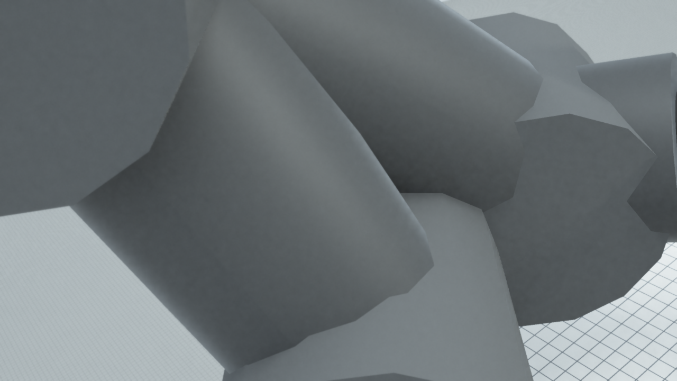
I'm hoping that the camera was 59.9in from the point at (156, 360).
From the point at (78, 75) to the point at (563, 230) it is 8.3in.
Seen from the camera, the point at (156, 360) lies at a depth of 56.7in.
